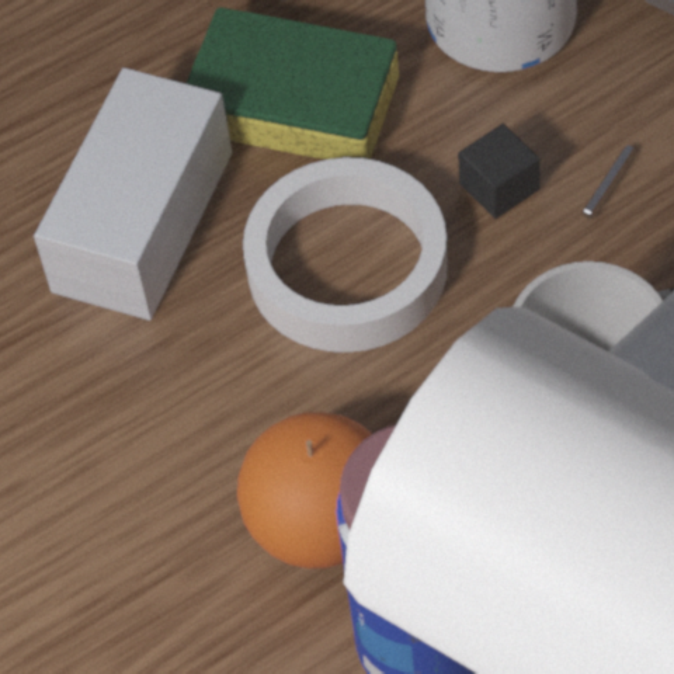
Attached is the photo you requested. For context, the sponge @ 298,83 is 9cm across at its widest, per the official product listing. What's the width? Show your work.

Actual span = 9.0 cm (as stated)
There's nothing to calculate: the width is 9.0 cm.
